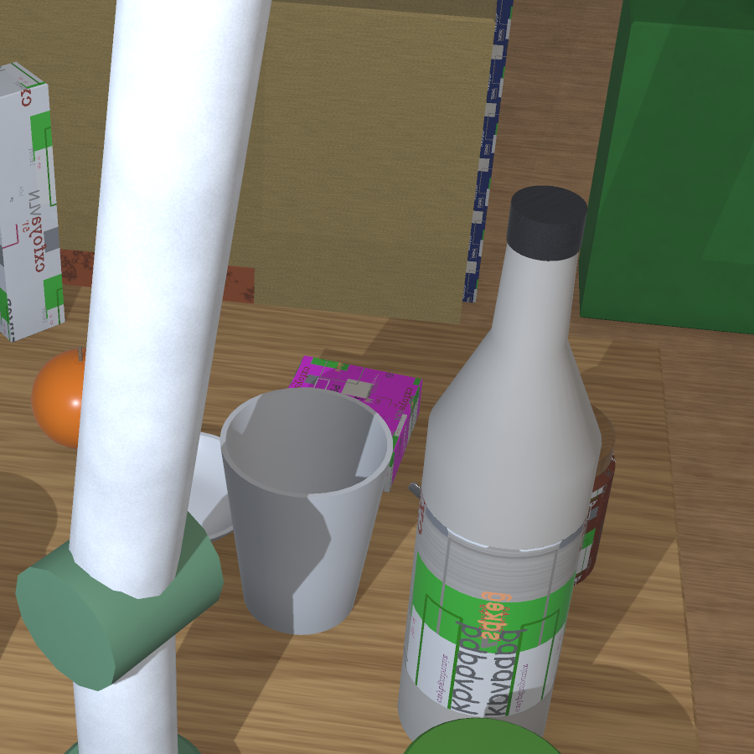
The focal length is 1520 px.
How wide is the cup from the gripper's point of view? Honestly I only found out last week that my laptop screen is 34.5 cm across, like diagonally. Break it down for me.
Distance ≈ 78.0 cm
Edges: (232, 521), (380, 498)
Apparent size = √((380 − 232)² + (521 − 498)²) = 150 px
Actual size = distance × apparent size / focal length = 78.0 × 150 / 1520 = 7.7 cm
